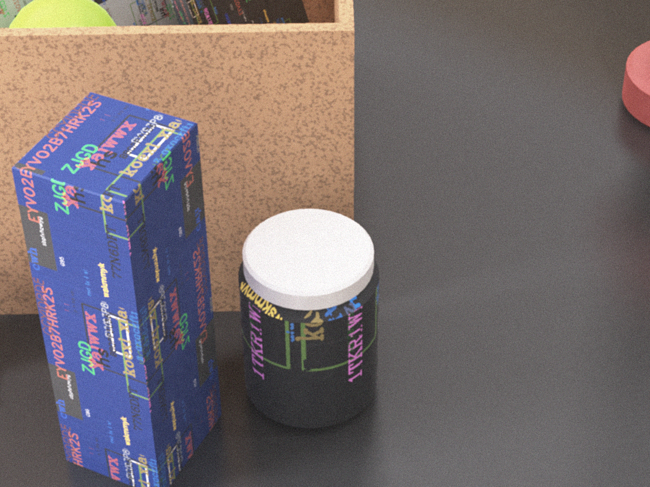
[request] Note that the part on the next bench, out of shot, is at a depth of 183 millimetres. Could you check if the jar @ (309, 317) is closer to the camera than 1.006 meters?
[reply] yes
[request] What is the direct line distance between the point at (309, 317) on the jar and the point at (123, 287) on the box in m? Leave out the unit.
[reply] 0.127
